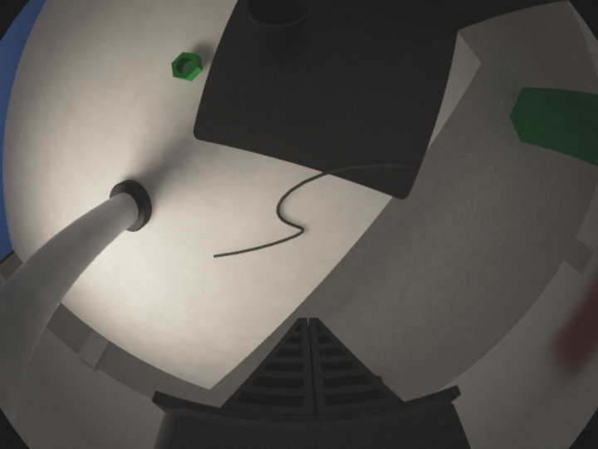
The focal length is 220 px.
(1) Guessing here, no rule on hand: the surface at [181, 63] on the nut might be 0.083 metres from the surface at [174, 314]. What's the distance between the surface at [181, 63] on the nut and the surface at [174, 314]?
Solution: 0.493 metres
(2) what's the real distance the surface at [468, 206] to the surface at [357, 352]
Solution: 1.412 metres
